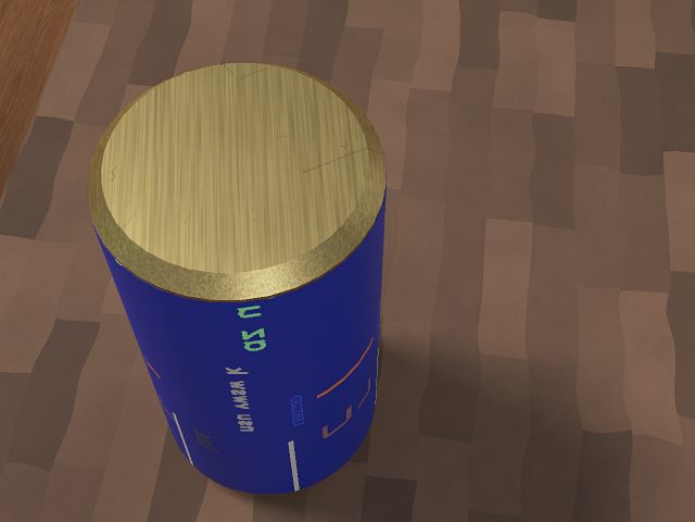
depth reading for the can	20.1 cm
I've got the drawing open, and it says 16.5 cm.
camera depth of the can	16.5 cm
